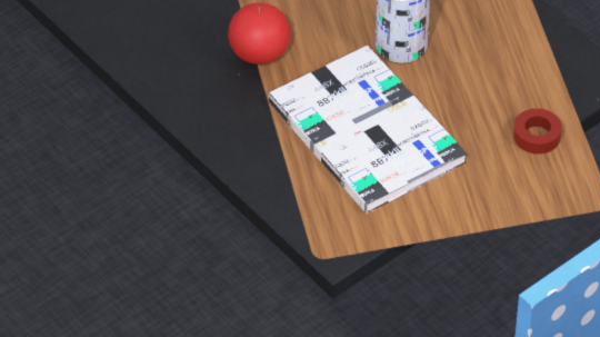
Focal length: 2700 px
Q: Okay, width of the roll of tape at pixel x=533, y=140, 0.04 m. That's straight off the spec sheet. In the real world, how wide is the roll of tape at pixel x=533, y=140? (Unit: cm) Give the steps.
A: True span = 4.0 cm (as stated)
So the width is 4.0 cm.
